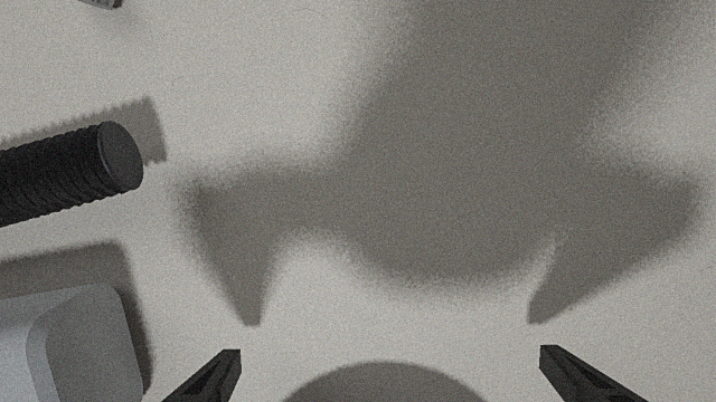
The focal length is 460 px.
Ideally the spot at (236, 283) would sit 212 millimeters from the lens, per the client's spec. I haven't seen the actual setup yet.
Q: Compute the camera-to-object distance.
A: The camera is 148 millimeters from the spot at (236, 283).
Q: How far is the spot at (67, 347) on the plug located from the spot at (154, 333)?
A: It's about 34 millimeters.
